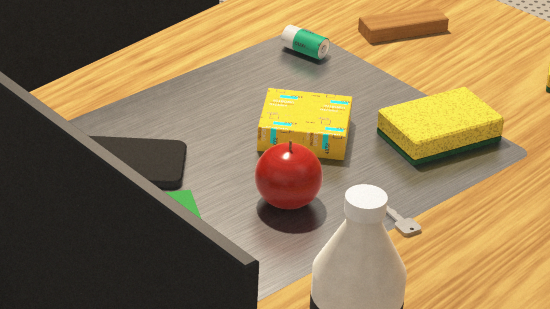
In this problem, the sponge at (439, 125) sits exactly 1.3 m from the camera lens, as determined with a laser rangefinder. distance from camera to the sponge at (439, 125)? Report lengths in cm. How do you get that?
Depth ≈ 130.0 cm, as given
Answer: 130.0 cm
